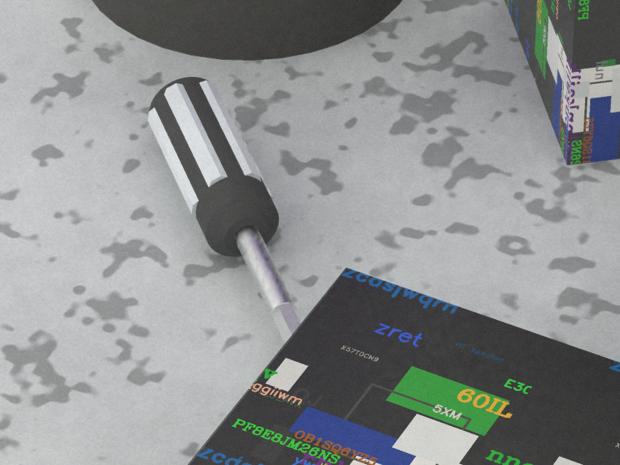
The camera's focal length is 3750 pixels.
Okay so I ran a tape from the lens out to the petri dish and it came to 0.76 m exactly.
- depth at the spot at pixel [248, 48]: 0.81 m
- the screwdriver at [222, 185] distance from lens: 0.75 m
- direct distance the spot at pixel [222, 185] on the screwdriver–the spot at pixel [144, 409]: 0.05 m
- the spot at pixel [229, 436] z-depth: 0.68 m
